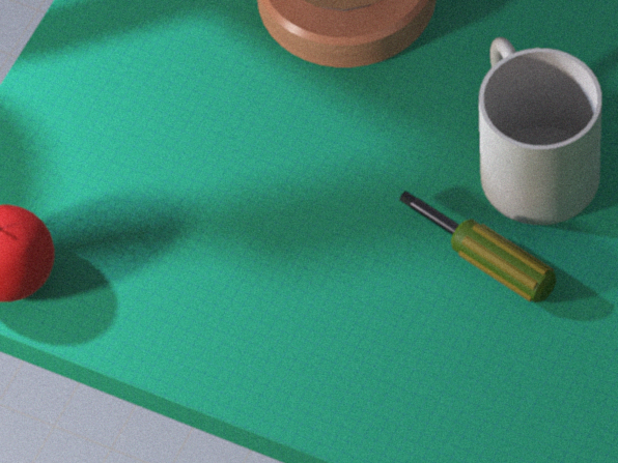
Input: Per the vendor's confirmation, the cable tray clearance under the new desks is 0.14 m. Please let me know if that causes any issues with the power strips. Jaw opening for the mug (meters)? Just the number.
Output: 0.08
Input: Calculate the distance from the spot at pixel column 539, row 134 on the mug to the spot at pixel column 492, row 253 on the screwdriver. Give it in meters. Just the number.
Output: 0.12
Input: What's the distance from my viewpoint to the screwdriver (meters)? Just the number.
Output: 2.43
